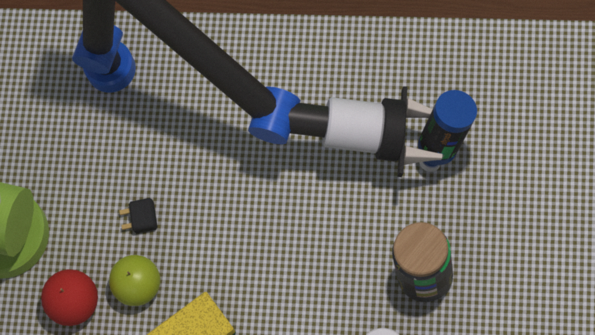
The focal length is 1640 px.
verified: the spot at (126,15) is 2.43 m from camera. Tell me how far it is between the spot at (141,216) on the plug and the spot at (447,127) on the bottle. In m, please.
about 0.46 m

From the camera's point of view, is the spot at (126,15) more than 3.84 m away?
no

